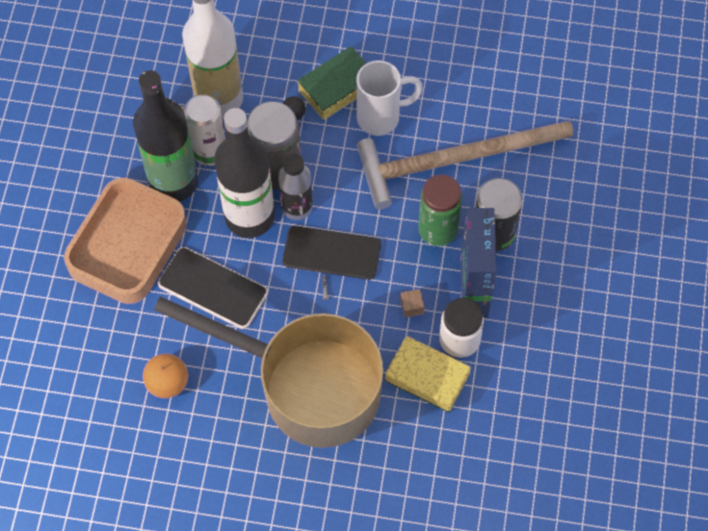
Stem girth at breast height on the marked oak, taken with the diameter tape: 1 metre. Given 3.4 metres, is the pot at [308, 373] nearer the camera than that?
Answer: Yes.
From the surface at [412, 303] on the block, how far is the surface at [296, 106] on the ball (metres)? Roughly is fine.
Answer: 0.4
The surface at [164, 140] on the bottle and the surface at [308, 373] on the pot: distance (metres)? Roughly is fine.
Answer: 0.4
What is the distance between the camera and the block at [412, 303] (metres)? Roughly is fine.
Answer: 2.3
